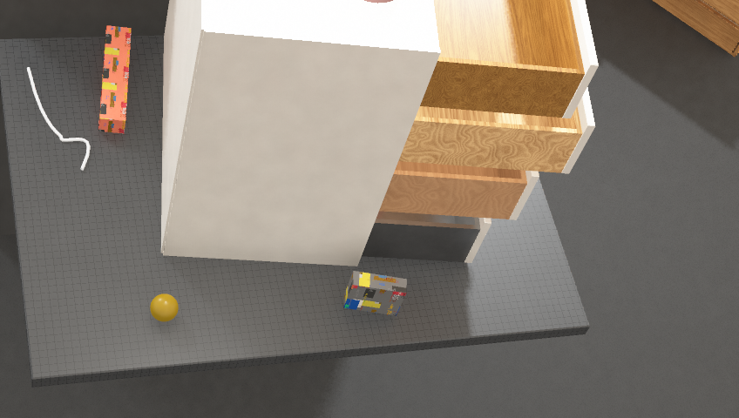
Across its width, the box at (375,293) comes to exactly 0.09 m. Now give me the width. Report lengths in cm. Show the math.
Physical size ≈ 9.0 cm (given)
So the width is 9.0 cm.
